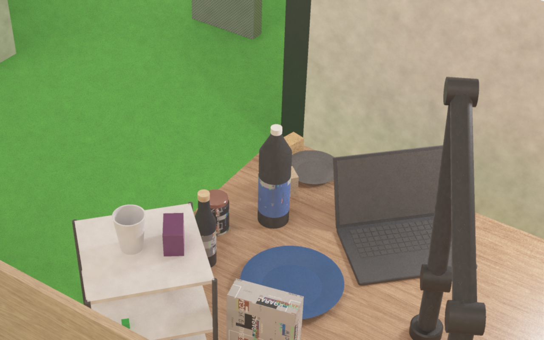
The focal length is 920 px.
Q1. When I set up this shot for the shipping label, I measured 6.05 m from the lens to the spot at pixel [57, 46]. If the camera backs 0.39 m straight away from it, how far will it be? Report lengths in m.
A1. 6.44 m

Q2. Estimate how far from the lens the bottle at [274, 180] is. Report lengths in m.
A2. 2.97 m

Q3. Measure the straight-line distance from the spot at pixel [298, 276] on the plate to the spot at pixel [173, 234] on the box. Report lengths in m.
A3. 0.65 m

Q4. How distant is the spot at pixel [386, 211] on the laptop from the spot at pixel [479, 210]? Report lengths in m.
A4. 0.54 m

